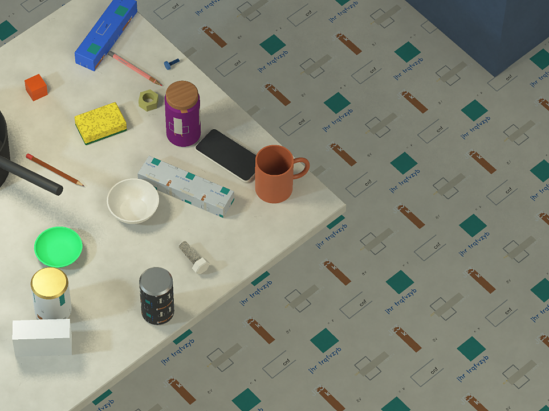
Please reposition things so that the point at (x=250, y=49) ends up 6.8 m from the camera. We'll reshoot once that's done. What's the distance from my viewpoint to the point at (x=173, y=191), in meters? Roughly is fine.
about 4.7 m
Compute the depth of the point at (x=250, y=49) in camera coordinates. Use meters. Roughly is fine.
about 5.7 m
